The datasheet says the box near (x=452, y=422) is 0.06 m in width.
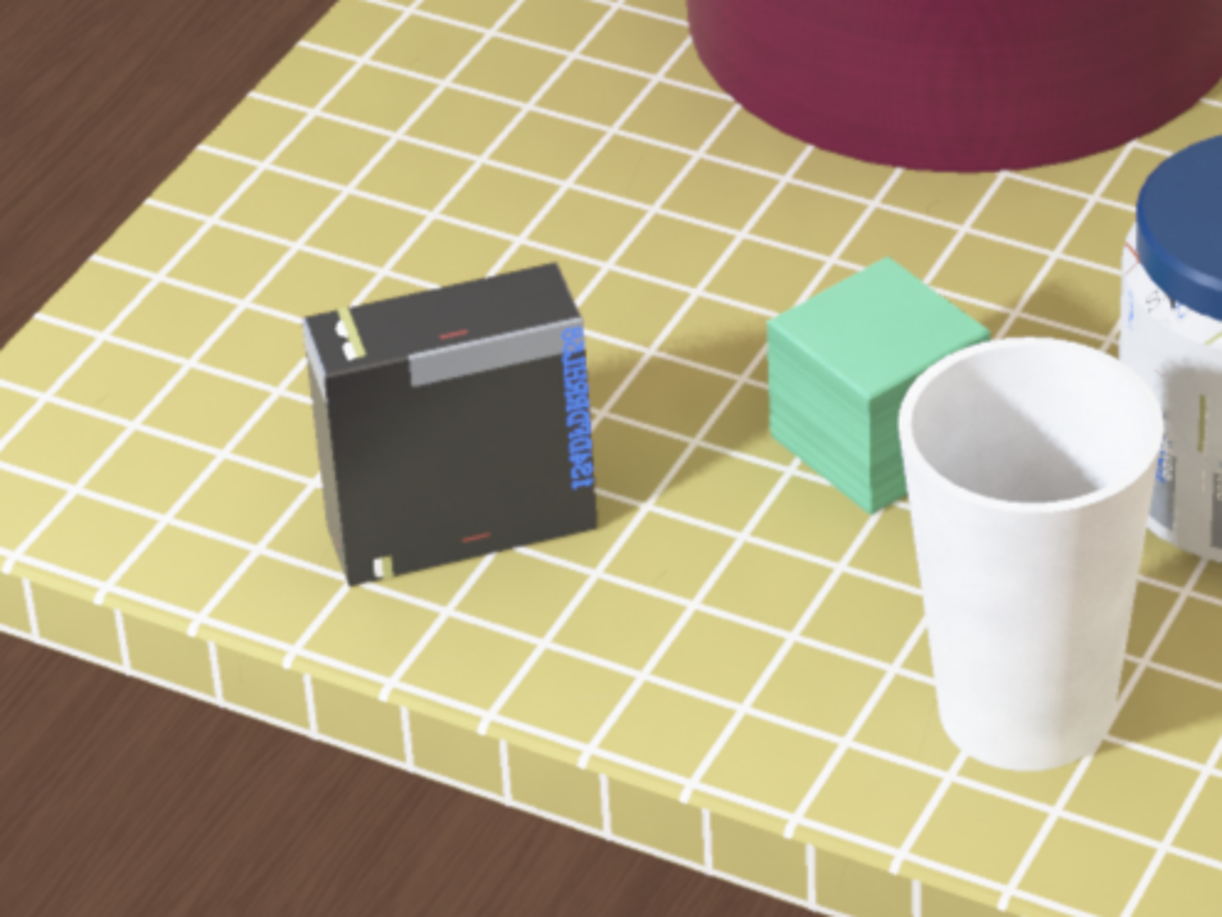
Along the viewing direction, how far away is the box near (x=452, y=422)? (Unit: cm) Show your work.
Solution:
True size ~ 6.0 cm, as given
Opposite edges: (318, 453), (588, 394)
Size in pixels = sqrt((588 - 318)**2 + (453 - 394)**2) = 276 px
Focal length ~ 4290 px
Depth = focal length * true size / size in pixels = 4290 * 6.0 / 276 = 93.3 cm
